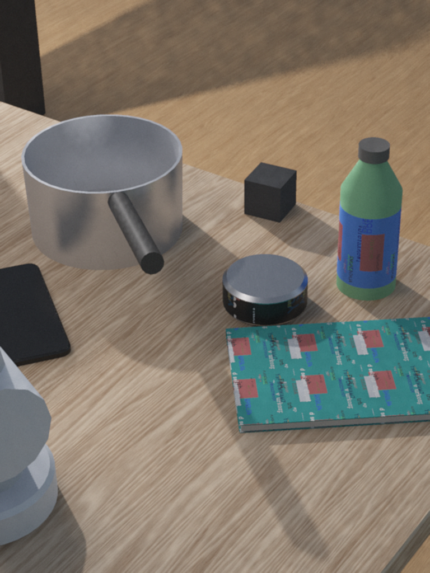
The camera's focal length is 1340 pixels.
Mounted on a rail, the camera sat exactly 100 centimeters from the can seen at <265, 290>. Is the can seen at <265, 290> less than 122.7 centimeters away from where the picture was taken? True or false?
True.
